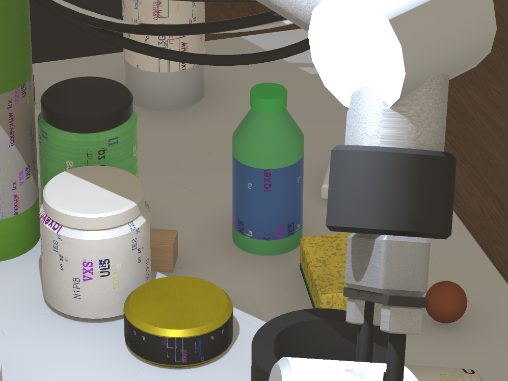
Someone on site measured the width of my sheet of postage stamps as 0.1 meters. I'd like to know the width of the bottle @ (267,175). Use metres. 0.06 m
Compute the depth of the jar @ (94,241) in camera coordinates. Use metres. 1.77 m
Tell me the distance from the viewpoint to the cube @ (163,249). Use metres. 1.86 m
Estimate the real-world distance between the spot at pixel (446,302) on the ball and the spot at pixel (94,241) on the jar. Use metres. 0.28 m
